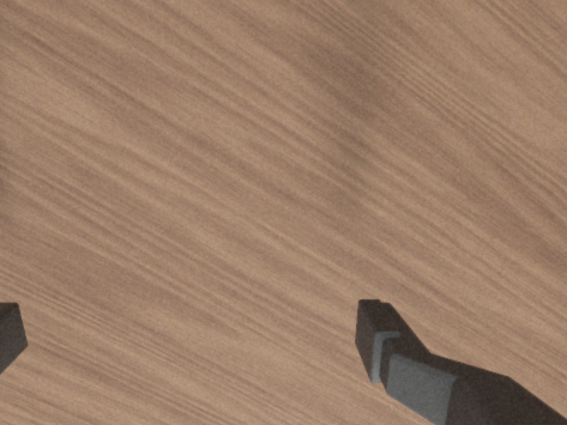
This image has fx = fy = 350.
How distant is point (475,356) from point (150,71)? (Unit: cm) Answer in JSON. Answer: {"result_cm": 16.5}
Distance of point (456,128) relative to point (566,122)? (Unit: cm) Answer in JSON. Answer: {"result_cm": 3.7}
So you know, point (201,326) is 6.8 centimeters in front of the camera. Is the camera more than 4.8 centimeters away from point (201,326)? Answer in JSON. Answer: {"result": true}
